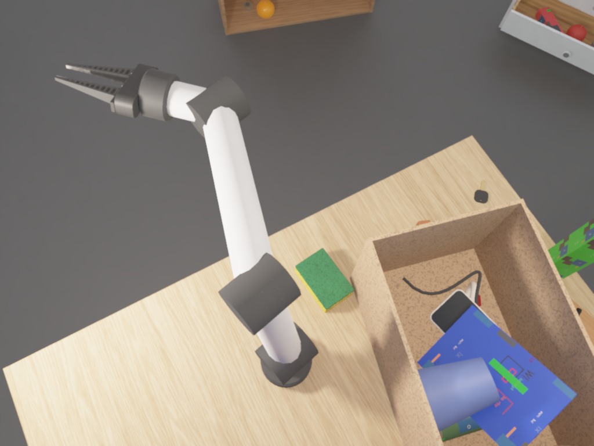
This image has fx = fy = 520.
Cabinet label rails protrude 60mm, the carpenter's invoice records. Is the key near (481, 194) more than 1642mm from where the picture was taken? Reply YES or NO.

NO

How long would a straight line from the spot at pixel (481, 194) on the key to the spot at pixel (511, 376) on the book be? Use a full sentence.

The segment joining the spot at pixel (481, 194) on the key and the spot at pixel (511, 376) on the book has a length of 412mm.

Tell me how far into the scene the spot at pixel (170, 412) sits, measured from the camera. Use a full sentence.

The range from the camera to the spot at pixel (170, 412) is 893mm.

